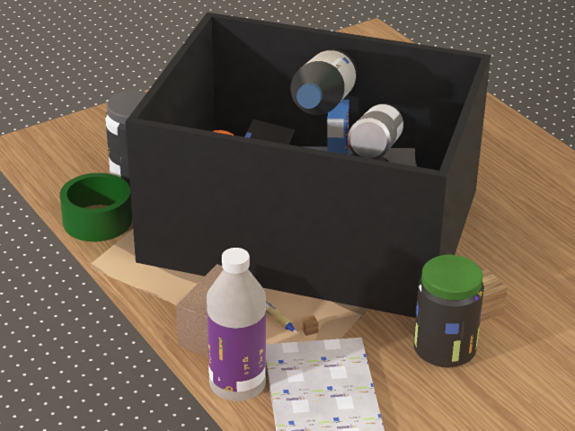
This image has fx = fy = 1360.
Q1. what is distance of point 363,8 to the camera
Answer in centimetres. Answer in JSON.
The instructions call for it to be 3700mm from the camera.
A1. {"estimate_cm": 410}

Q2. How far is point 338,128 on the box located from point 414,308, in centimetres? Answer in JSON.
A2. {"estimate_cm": 27}

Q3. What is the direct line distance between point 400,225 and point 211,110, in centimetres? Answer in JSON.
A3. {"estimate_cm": 44}

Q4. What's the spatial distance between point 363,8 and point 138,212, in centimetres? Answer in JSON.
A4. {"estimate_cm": 248}

